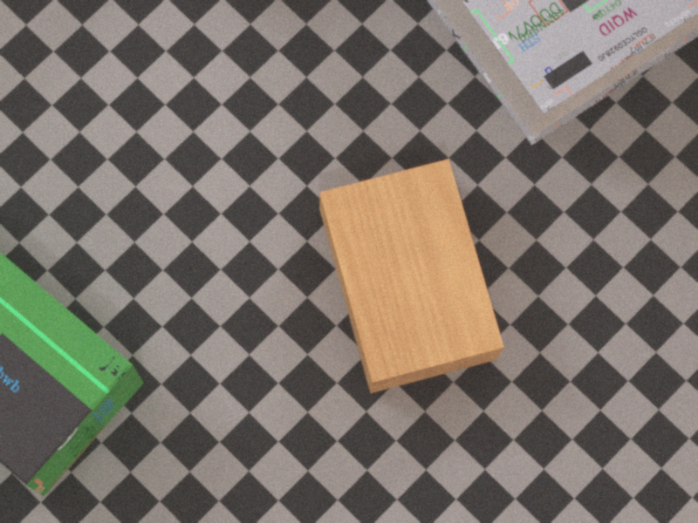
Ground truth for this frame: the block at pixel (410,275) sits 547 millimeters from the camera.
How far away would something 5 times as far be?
2735 millimeters
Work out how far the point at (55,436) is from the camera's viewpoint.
521 millimeters
